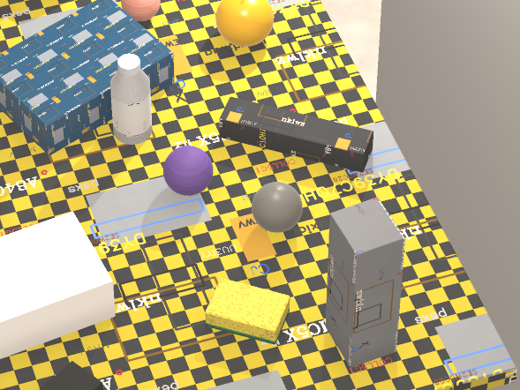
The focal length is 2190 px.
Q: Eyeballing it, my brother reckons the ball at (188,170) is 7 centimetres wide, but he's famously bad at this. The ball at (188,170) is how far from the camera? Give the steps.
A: Actual size ~ 6.4 cm
Edges: (163, 170), (212, 170)
Size in the image = 212 - 163 = 49 px
Depth = focal length * actual size / size in the image = 2190 * 6.4 / 49 = 286.0 cm
